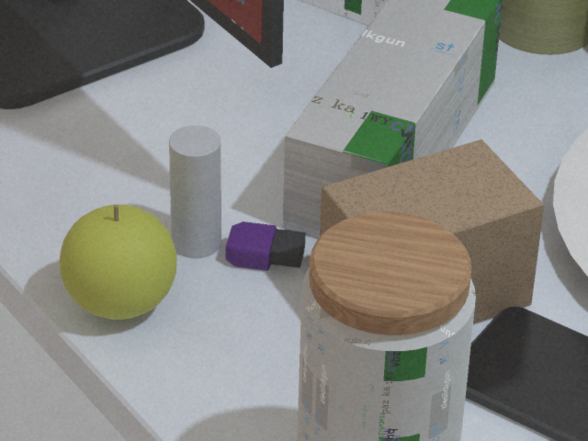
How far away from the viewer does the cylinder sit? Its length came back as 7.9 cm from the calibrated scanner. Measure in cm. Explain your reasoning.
Real span ≈ 7.9 cm (from the question)
Opposite edges: (195, 125), (195, 257)
Apparent span = 257 − 125 = 132 px
Focal length ≈ 2020 px
Depth = focal length × real span / apparent span = 2020 × 7.9 / 132 = 120.9 cm
